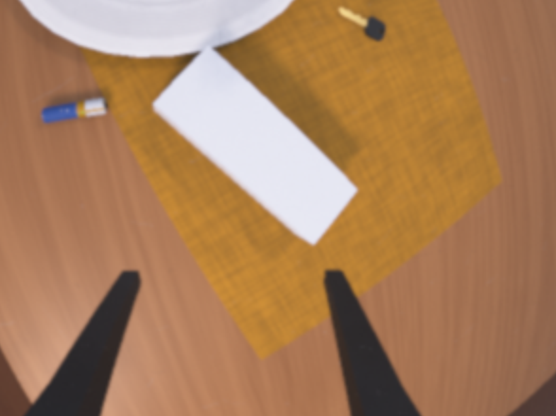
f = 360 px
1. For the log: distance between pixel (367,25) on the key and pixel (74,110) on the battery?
About 23.1 cm.
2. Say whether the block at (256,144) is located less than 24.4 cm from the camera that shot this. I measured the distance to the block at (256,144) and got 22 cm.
yes
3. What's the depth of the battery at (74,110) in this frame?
It's 20.2 cm away.
